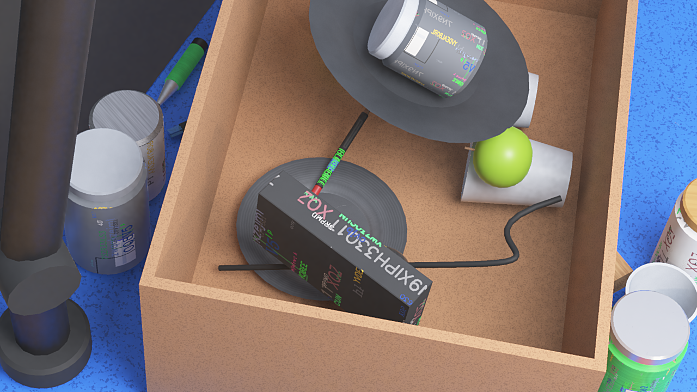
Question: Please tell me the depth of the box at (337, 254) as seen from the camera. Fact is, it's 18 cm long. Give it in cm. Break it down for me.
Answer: Real size ≈ 18.0 cm (given)
Opposite edges: (258, 198), (420, 319)
Apparent size = √((420 - 258)² + (319 - 198)²) = 202 px
Focal length ≈ 1550 px
Depth = focal length · real size / apparent size = 1550 · 18.0 / 202 = 138.1 cm
